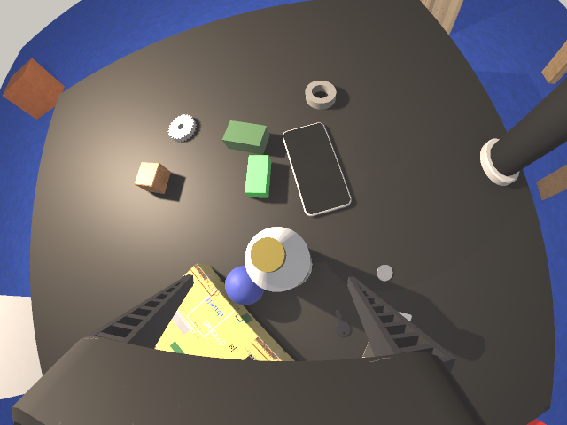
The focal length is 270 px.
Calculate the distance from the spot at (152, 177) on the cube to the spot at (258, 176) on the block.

18.4 centimetres

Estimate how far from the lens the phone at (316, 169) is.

41.8 centimetres

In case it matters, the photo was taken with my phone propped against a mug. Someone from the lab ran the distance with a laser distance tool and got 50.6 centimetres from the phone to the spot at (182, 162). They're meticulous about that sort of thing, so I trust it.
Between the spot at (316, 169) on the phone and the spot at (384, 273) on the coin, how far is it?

21 centimetres

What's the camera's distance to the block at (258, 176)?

44.5 centimetres

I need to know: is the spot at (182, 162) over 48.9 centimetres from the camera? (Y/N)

Y

